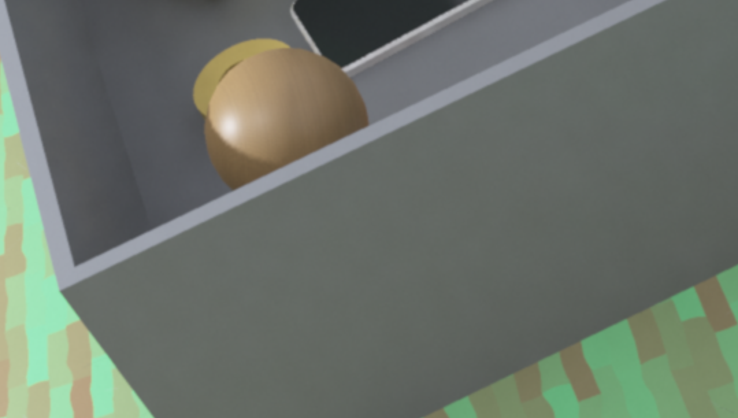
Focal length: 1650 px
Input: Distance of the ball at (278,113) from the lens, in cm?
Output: 69.1
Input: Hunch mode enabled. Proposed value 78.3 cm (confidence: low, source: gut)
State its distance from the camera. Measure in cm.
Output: 69.1
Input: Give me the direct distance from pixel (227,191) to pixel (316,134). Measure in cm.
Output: 19.2
